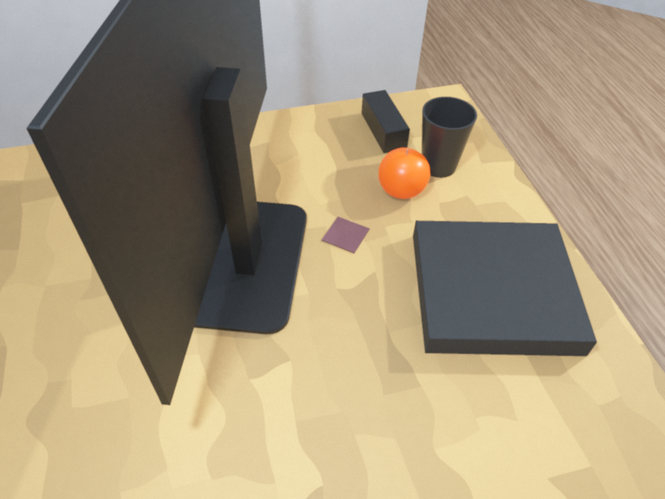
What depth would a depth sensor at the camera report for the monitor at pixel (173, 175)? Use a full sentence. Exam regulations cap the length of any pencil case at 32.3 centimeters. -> The monitor at pixel (173, 175) sits 47.8 centimeters from the camera.
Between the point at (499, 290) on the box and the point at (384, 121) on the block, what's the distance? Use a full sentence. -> As the crow flies, the point at (499, 290) on the box to the point at (384, 121) on the block is 34.9 centimeters.
